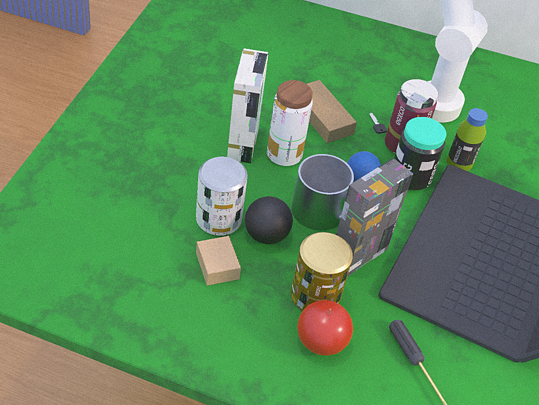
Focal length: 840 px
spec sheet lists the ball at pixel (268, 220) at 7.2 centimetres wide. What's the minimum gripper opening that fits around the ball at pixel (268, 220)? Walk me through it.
True span ≈ 7.2 cm (your figure)
Answer: 7.2 cm
